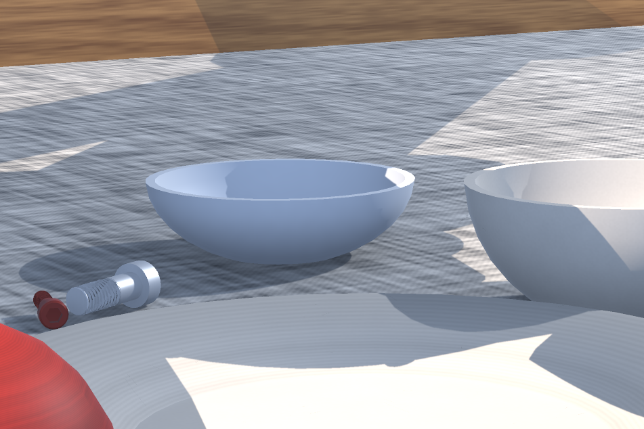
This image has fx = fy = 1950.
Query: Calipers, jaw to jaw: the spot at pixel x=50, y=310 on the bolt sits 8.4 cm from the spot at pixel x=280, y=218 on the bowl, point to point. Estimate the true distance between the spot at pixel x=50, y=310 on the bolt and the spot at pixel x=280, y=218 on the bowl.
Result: According to the information above, 8.4 cm.
